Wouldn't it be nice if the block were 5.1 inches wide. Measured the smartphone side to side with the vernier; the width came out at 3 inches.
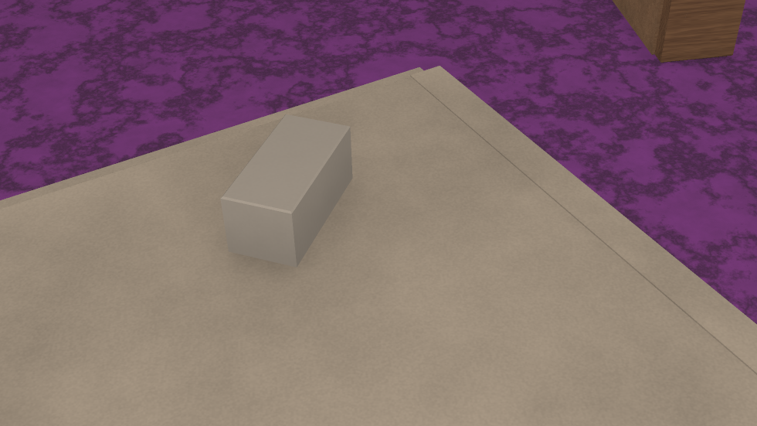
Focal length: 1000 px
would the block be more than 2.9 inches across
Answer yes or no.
No
